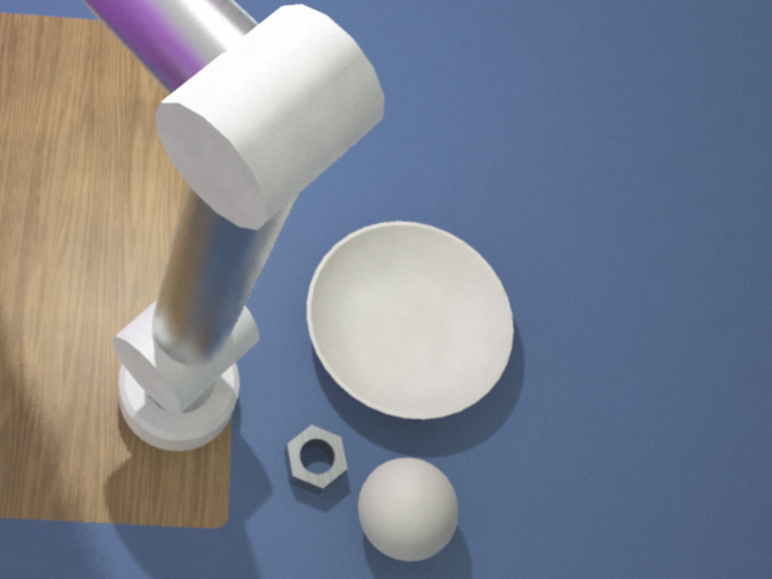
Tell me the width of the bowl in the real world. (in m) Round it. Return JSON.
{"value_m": 0.15}
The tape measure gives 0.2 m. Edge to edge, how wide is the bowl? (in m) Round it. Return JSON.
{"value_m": 0.2}
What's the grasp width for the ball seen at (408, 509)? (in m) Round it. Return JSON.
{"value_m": 0.09}
